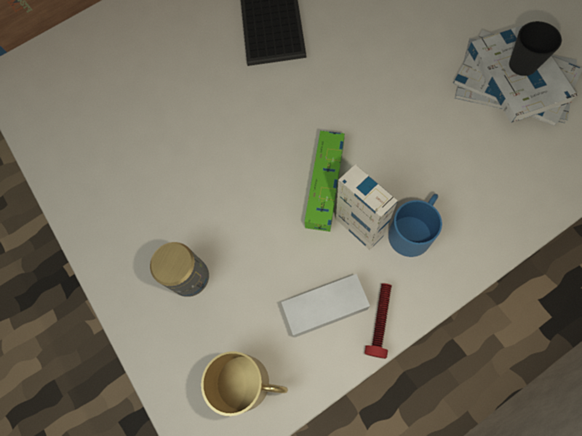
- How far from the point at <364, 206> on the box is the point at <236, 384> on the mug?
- 37 cm.
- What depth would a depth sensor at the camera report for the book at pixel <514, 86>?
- 88.1 cm.
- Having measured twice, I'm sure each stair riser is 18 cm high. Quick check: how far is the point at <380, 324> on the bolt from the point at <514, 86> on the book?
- 52.8 cm.
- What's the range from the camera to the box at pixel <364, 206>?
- 69.3 cm.
